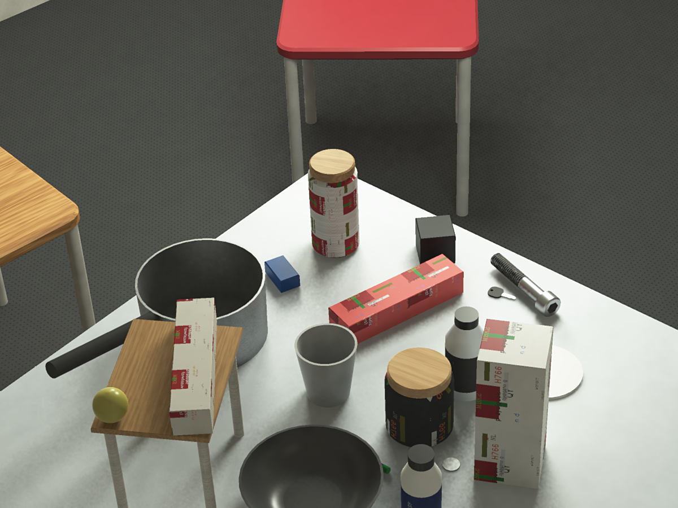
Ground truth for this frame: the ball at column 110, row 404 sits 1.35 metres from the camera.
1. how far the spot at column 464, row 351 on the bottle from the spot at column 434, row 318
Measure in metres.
0.15
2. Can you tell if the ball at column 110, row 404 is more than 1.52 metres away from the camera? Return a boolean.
false
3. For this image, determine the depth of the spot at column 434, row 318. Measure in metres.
1.66
